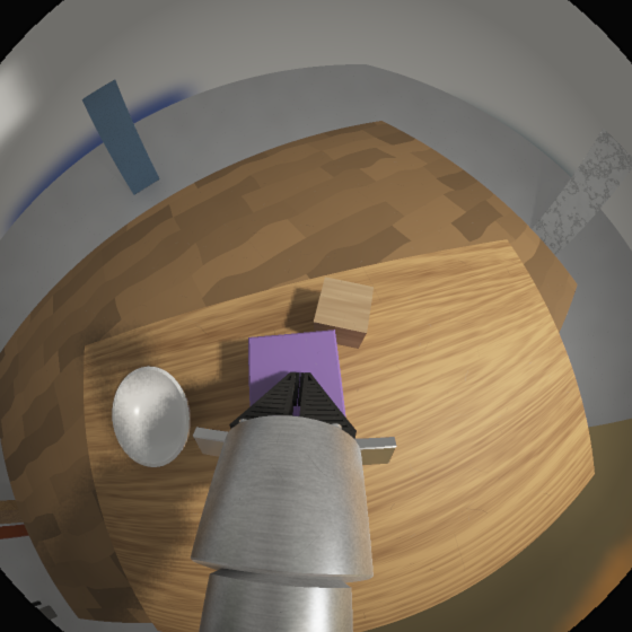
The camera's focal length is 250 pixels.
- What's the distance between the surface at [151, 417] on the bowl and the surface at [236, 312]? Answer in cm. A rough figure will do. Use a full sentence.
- Measured in 3D, the distance from the surface at [151, 417] on the bowl to the surface at [236, 312] is 13 cm.
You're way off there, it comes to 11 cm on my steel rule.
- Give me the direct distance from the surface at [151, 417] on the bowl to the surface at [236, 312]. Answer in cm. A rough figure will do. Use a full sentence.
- A string stretched from the surface at [151, 417] on the bowl to the surface at [236, 312] would measure 11 cm.
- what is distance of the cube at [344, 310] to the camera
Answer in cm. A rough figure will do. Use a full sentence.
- In camera coordinates, the cube at [344, 310] has a depth of 16 cm.
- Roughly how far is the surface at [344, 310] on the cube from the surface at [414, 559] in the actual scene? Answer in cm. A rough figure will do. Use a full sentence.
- The Euclidean distance from the surface at [344, 310] on the cube to the surface at [414, 559] measures 19 cm.
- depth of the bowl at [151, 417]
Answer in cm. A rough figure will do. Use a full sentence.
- The camera sees the bowl at [151, 417] at a depth of 15 cm.
